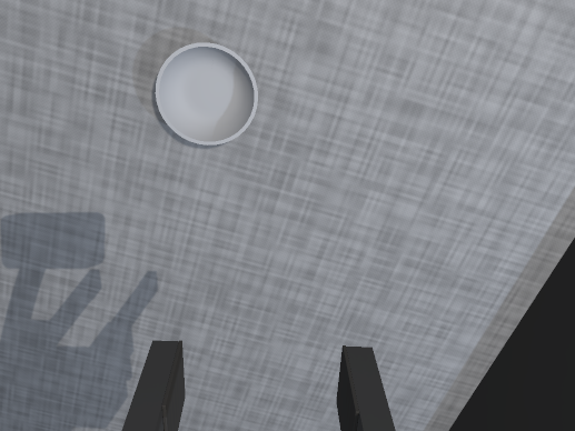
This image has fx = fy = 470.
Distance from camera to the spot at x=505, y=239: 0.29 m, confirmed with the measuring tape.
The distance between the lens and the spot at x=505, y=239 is 0.29 m.
